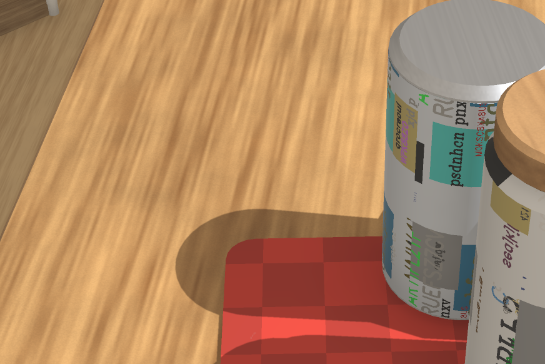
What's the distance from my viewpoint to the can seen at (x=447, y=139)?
About 19 inches
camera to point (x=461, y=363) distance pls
About 20.9 inches
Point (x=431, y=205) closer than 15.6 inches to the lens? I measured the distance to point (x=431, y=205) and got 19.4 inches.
No
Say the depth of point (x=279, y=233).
About 22.8 inches
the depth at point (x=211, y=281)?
About 22 inches
